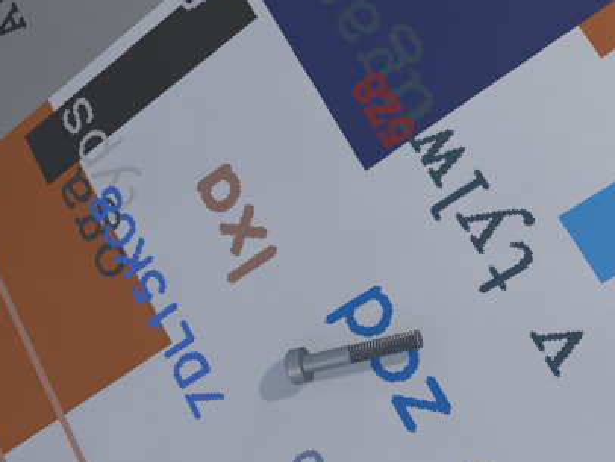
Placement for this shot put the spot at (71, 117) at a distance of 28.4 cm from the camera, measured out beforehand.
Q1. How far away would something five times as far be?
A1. 142 cm

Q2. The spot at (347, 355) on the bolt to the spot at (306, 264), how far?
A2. 3.4 cm

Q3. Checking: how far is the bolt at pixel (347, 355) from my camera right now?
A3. 22.9 cm

